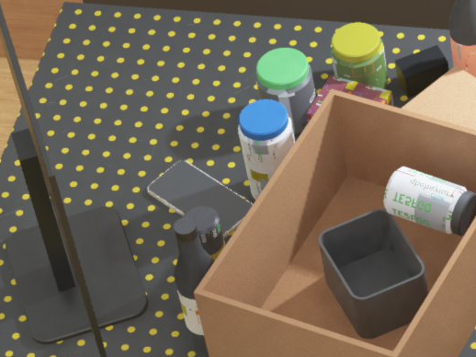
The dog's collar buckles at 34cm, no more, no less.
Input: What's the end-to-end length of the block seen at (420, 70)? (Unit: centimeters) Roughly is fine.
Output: The overall length of the block seen at (420, 70) works out to 8cm.
